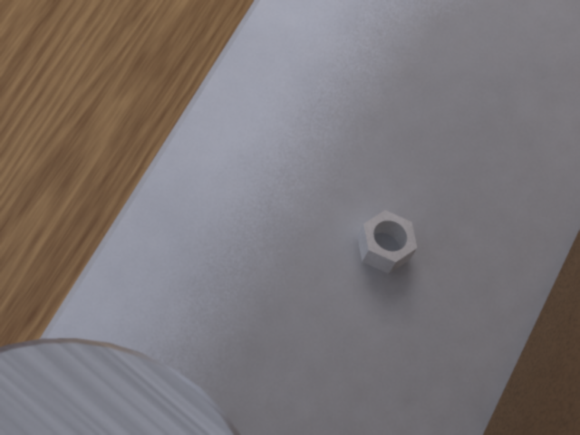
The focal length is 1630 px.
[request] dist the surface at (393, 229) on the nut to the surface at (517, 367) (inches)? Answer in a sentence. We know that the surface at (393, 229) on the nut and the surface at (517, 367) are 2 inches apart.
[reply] The straight-line distance between the surface at (393, 229) on the nut and the surface at (517, 367) is 2 inches.
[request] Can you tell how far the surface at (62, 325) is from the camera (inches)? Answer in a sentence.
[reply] The distance from the camera to the surface at (62, 325) is 16 inches.
